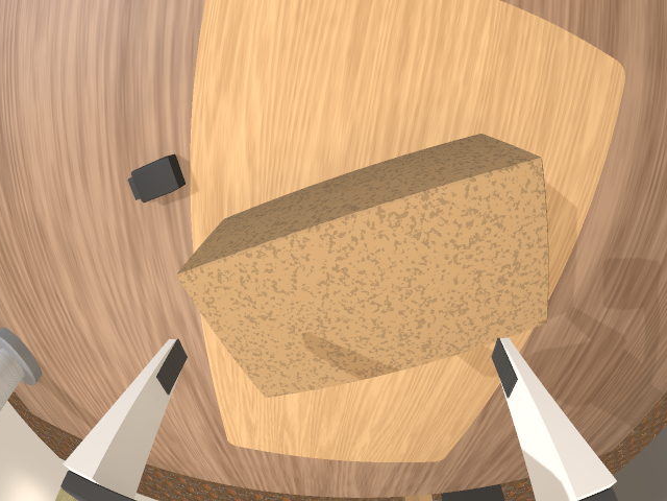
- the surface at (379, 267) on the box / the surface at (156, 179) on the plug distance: 13.4 cm.
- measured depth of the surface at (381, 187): 12.4 cm.
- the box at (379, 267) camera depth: 11.8 cm.
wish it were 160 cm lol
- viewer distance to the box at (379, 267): 11.8 cm.
